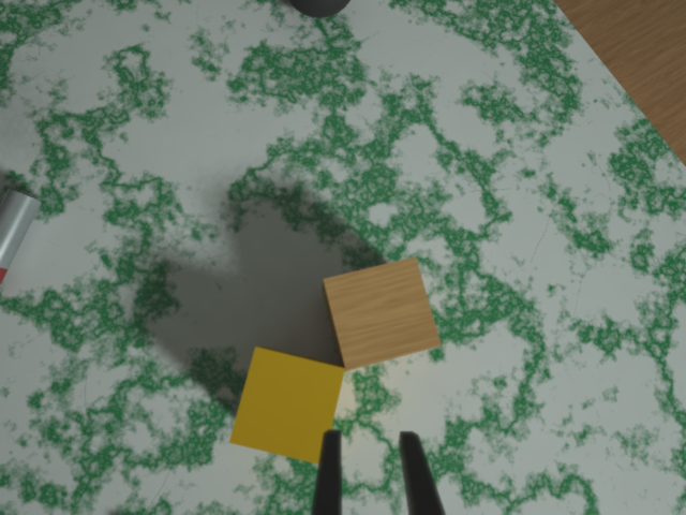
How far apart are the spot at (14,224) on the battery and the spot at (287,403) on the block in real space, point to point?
15.4 cm
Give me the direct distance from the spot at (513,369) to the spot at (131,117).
23.7 cm
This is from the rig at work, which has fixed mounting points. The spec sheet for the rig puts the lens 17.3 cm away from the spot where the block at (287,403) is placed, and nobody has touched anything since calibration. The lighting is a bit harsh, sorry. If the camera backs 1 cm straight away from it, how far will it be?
18.3 cm
